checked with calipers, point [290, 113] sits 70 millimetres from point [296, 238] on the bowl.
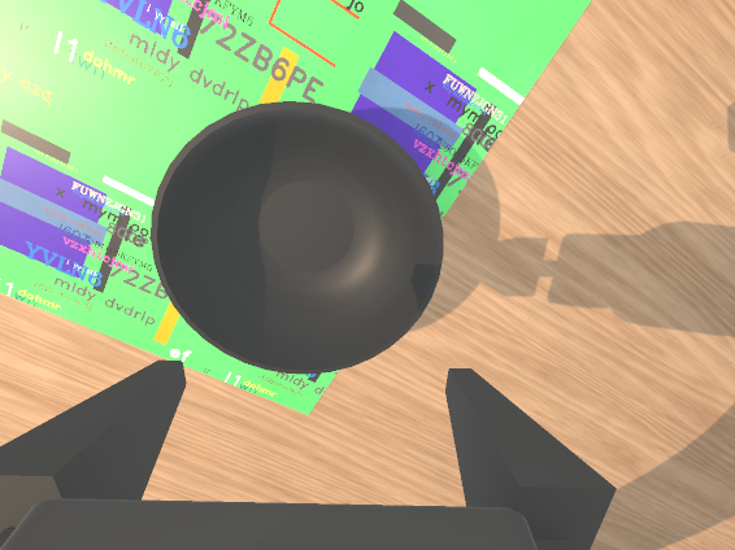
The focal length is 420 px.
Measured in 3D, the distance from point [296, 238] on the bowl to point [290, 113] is 70 millimetres.
